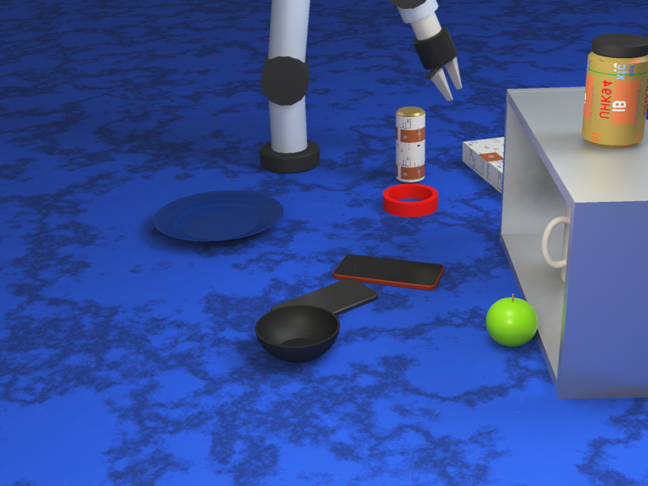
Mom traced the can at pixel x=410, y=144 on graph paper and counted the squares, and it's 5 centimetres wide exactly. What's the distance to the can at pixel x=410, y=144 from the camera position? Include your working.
True size = 5.0 cm (as stated)
Endpoints: (396, 144), (424, 144)
Size in the image = 424 - 396 = 28 px
Focal length ≈ 910 px
Depth = focal length · true size / size in the image = 910 · 5.0 / 28 = 162.5 cm
